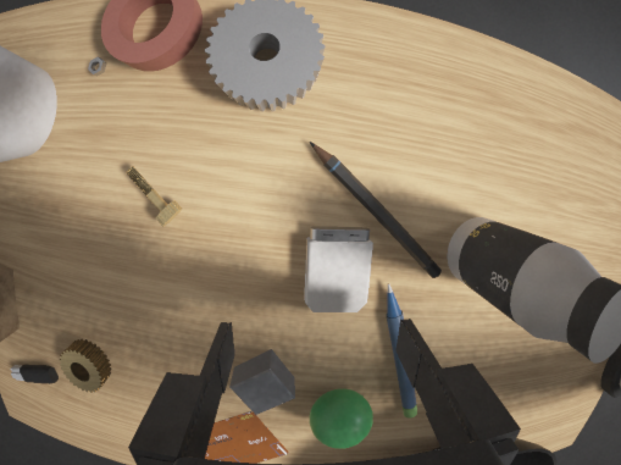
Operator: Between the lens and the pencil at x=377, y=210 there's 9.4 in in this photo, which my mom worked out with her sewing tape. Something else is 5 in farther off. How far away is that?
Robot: 14.4 in
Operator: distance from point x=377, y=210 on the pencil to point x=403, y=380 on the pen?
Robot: 6.2 in
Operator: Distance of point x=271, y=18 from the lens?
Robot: 7.2 in
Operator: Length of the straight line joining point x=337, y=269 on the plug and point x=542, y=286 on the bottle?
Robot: 5.5 in
